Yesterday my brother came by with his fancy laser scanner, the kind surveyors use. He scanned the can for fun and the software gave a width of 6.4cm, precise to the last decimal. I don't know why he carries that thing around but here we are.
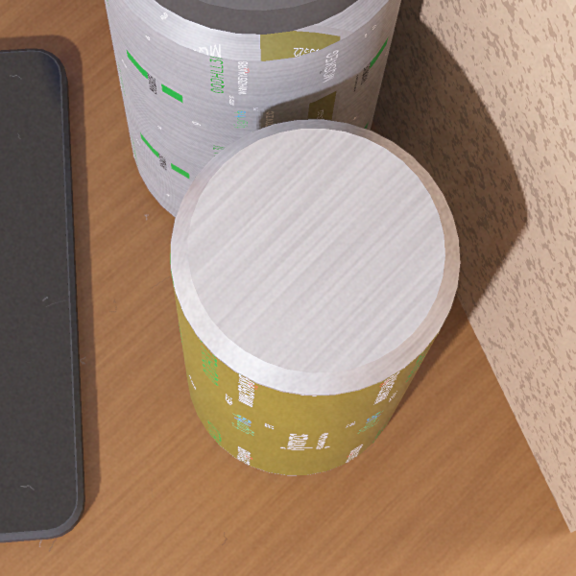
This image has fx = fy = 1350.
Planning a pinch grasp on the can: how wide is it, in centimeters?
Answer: 6.4 centimeters wide.
